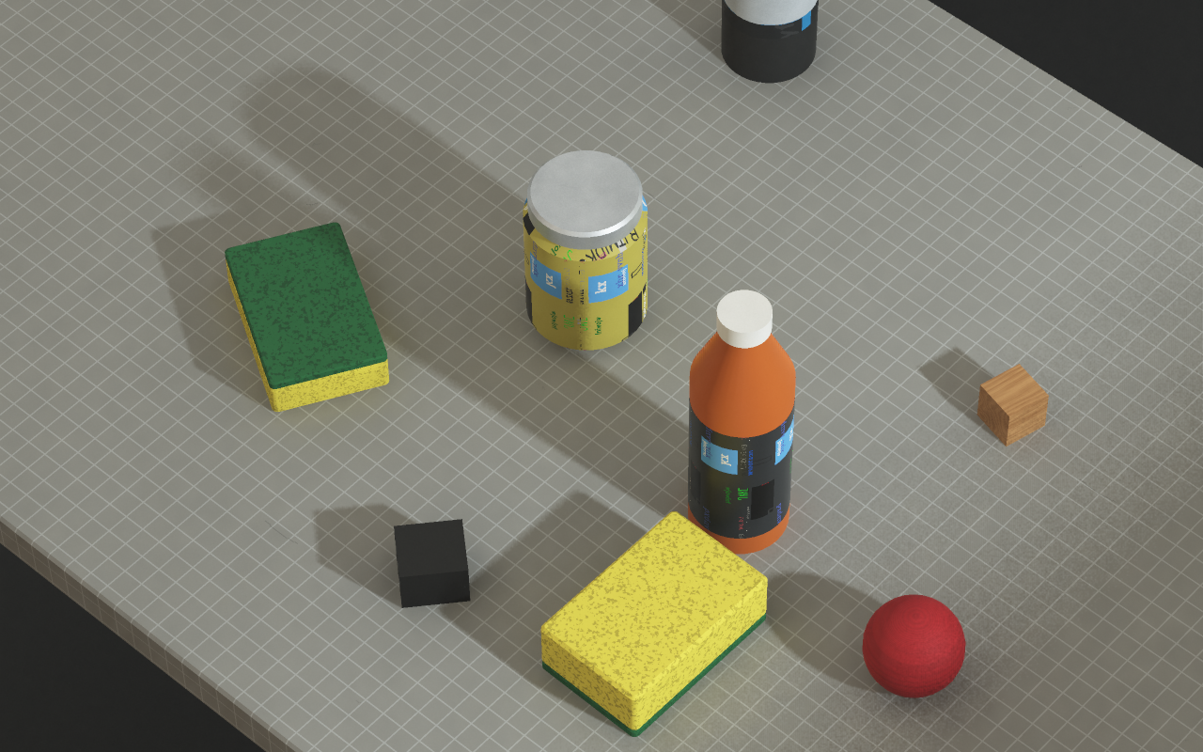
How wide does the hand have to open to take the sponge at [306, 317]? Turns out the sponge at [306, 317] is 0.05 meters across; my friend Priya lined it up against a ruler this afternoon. 0.05 meters
